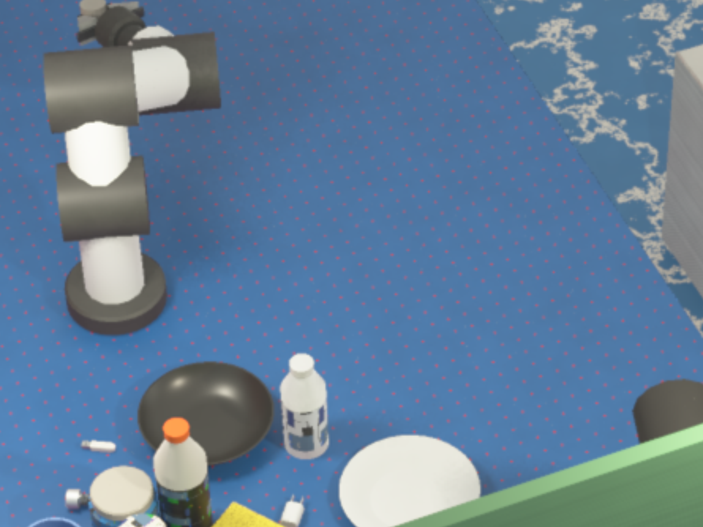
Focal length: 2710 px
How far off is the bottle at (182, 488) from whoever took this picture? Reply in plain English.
Relative to the camera, the bottle at (182, 488) sits at a depth of 3.29 m.
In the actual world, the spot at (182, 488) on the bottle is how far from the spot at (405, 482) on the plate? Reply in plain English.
Measured point to point, the spot at (182, 488) on the bottle and the spot at (405, 482) on the plate are 0.31 m apart.
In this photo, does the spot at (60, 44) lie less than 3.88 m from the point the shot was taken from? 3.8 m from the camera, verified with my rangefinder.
yes
